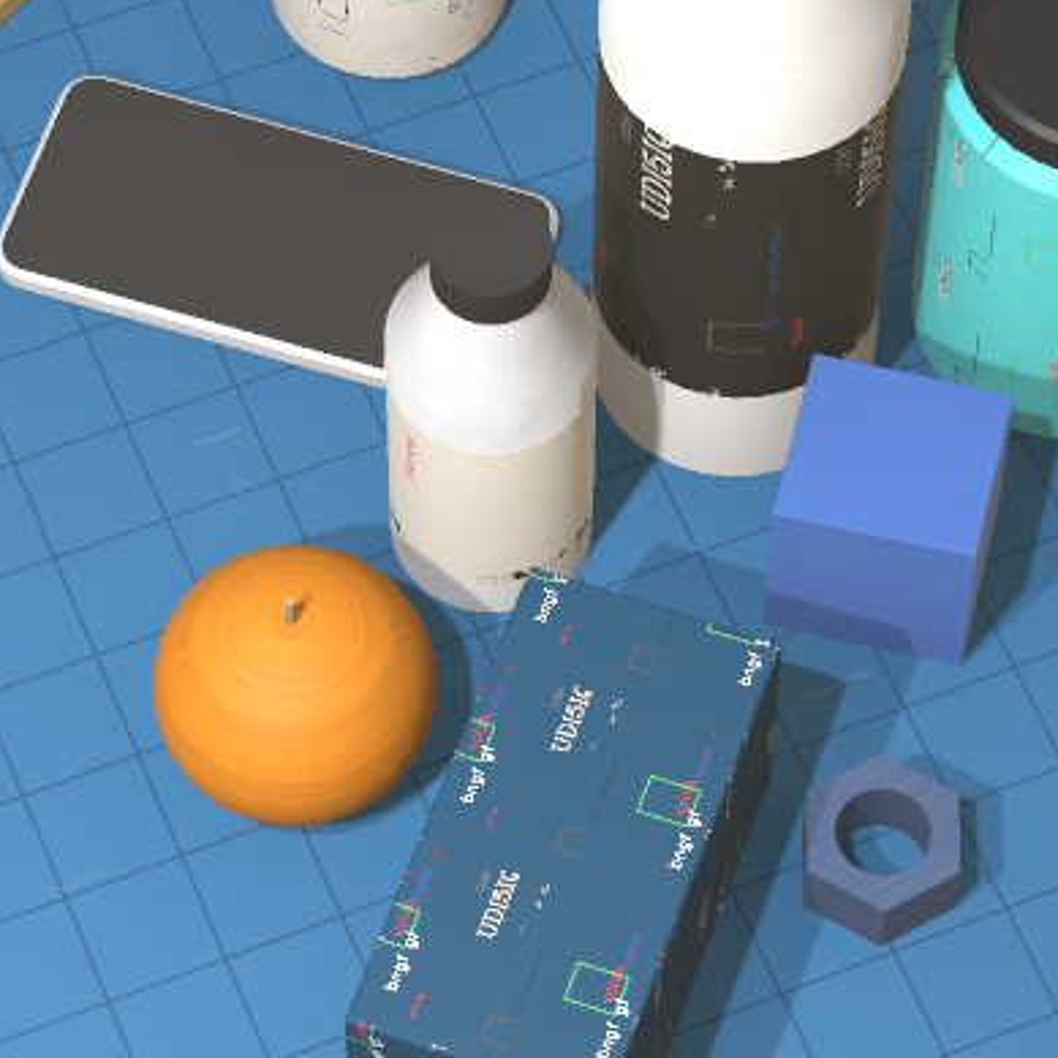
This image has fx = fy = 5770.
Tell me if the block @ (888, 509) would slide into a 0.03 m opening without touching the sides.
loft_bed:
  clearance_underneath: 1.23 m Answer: No
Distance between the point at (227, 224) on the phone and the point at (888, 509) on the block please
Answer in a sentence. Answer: It comes to 0.21 m.
